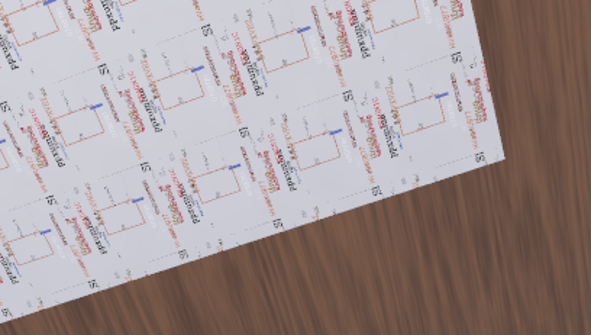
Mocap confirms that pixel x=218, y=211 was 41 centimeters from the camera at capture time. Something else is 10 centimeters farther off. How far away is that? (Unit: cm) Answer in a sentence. It works out to 51 centimeters.
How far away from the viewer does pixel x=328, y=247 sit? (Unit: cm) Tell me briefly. 42.6 centimeters from the camera.
